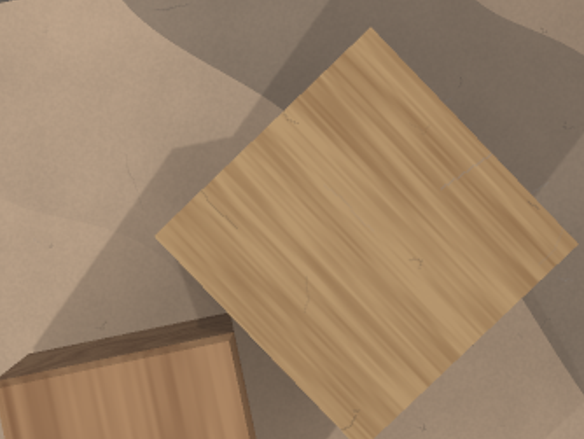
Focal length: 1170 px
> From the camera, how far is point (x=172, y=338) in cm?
Point (x=172, y=338) has a depth from the camera of 21.2 centimetres.
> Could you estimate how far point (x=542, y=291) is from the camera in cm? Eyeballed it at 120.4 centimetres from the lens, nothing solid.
Relative to the camera, point (x=542, y=291) sits at a depth of 24.8 centimetres.
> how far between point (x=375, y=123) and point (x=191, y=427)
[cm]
A straight line from point (x=375, y=123) to point (x=191, y=427) would be 6 centimetres long.
